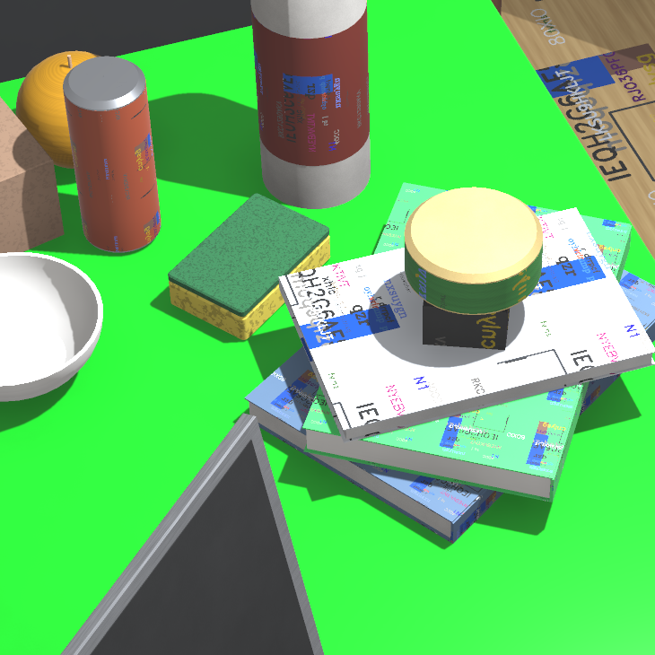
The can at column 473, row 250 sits 1.4 m from the camera.
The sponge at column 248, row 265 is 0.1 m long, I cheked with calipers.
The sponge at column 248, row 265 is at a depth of 1.5 m.
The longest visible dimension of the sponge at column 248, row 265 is 0.1 m.
